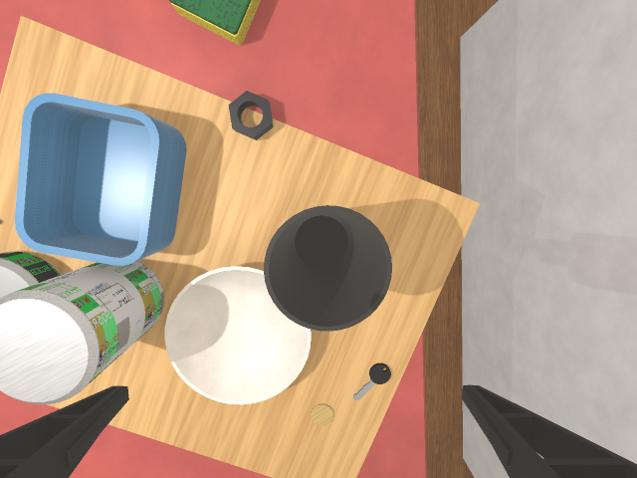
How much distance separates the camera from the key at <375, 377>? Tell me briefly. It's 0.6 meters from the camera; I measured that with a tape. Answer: The depth is 0.6 meters.
